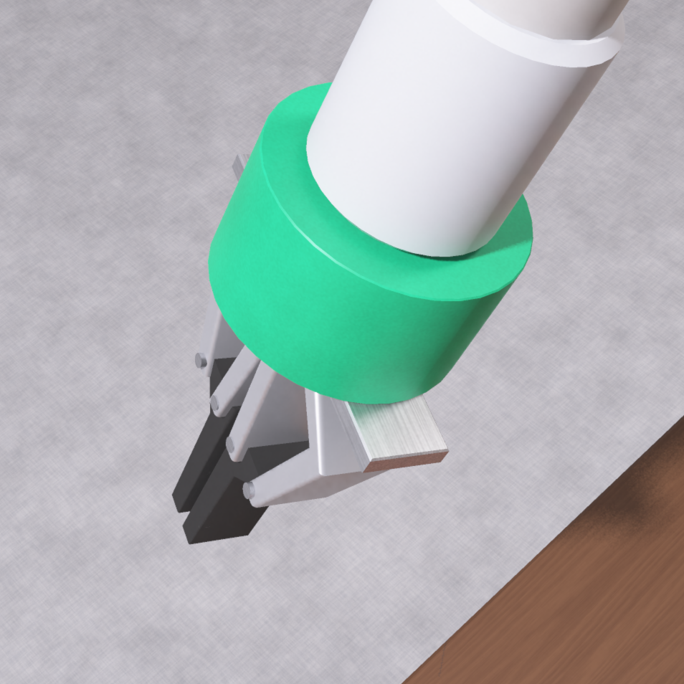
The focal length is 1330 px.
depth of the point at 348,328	299 mm.
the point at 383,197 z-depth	284 mm.
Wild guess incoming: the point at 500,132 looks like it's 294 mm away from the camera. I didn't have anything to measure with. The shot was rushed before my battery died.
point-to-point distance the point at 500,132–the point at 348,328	59 mm.
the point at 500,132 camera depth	268 mm.
